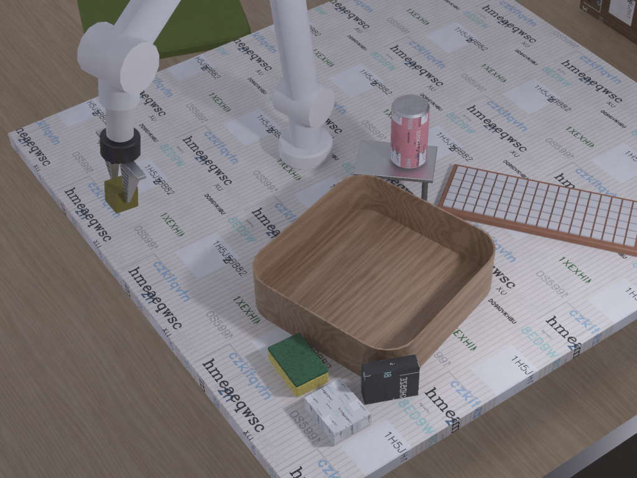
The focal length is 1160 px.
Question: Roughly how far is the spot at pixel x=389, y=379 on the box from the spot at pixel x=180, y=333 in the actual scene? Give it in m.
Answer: 0.37 metres.

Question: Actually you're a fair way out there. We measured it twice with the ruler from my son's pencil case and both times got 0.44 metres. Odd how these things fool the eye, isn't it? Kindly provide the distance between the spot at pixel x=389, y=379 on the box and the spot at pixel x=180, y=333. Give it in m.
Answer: 0.44 metres.

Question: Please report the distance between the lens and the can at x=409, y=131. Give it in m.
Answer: 2.38 metres.

